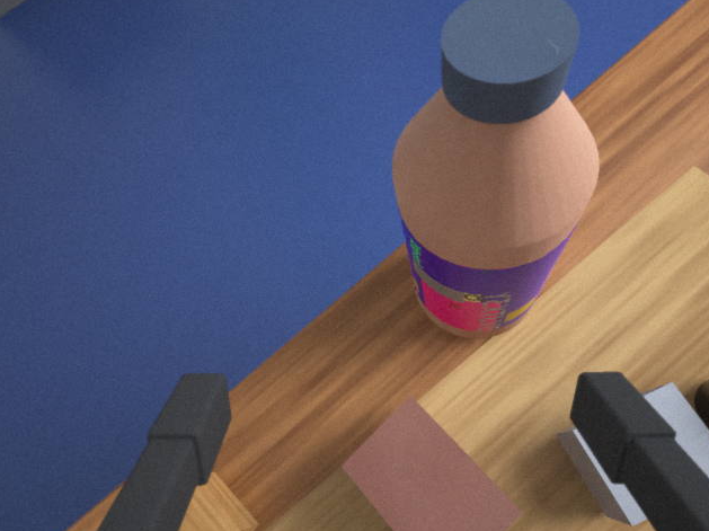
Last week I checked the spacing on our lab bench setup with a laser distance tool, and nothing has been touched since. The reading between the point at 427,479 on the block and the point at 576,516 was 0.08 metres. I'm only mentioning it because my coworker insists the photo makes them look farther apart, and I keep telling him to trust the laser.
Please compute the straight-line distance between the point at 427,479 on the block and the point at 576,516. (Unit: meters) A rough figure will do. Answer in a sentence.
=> No need to estimate: it's 0.08 metres.
